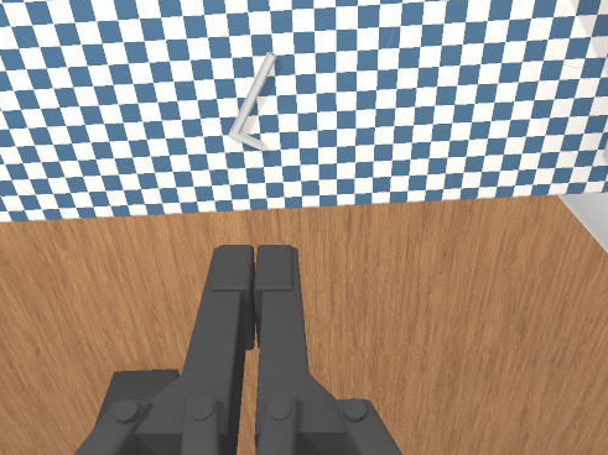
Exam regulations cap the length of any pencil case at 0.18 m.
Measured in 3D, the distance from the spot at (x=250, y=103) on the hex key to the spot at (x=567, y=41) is 0.125 m.
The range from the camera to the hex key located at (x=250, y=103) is 0.196 m.
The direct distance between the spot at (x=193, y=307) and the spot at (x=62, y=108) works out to 1.066 m.
